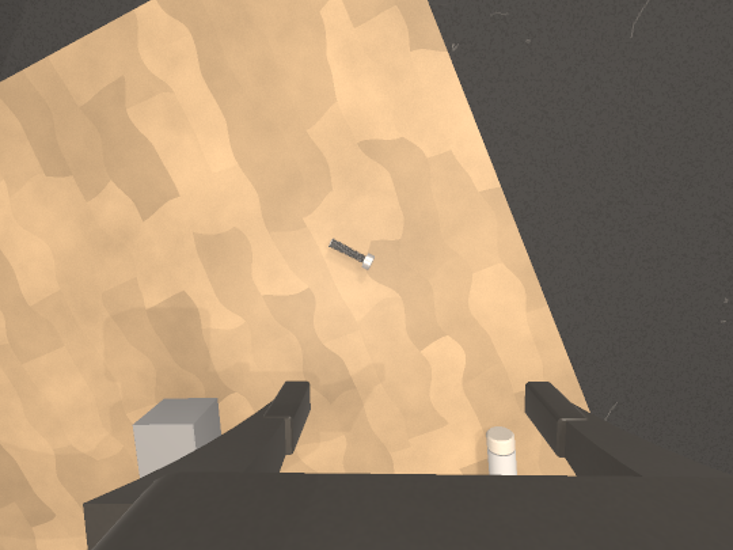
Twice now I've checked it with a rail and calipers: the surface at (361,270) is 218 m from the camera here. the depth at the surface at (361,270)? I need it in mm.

218 m can't be right. It looks like about 218 mm.

